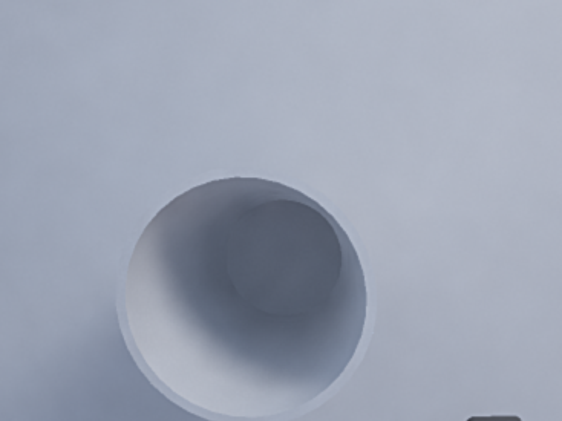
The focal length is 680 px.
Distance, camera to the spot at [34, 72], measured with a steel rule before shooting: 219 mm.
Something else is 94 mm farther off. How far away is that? That comes to 313 mm.
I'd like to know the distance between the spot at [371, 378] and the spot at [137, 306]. 88 mm
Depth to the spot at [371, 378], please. That's 211 mm.
